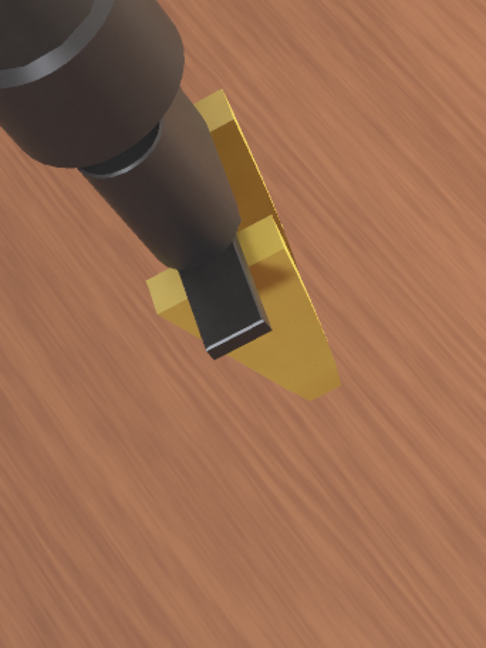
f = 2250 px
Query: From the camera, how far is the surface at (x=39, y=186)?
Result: About 107.3 cm.
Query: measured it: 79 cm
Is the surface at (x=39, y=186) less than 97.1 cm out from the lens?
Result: Yes.
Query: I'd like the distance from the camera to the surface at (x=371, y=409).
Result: About 72 cm.
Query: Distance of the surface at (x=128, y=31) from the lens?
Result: About 37.7 cm.
